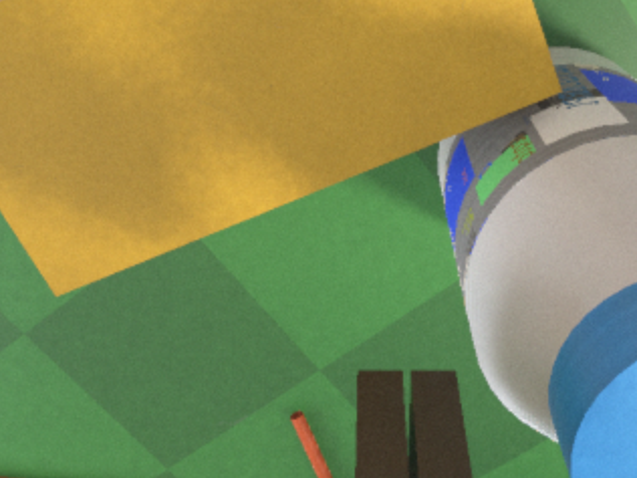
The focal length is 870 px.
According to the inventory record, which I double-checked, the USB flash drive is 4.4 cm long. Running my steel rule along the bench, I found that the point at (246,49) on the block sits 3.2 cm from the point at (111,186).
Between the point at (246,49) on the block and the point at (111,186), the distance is 3.2 cm.
